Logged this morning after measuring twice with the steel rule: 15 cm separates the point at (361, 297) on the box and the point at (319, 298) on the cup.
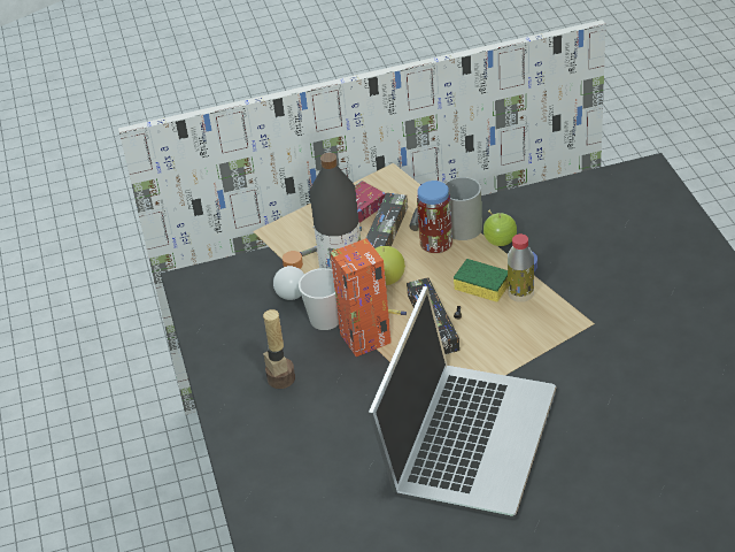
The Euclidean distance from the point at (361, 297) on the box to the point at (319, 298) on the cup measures 15 cm.
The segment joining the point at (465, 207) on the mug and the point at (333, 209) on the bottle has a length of 44 cm.
